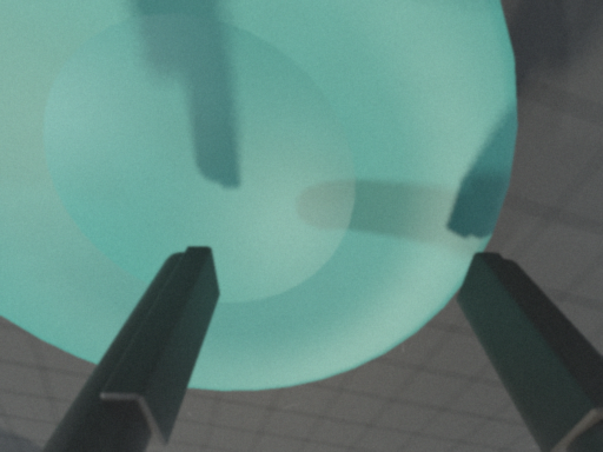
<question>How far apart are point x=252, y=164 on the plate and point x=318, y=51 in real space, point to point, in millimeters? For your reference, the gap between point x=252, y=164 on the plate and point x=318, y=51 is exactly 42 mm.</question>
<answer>42 mm.</answer>
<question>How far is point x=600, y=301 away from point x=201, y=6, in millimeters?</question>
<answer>208 mm.</answer>
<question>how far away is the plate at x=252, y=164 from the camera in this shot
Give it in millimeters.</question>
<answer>108 mm.</answer>
